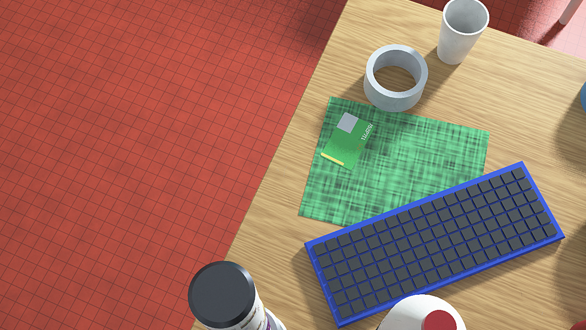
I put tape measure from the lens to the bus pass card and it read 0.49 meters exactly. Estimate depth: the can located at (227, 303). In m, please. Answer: 0.487
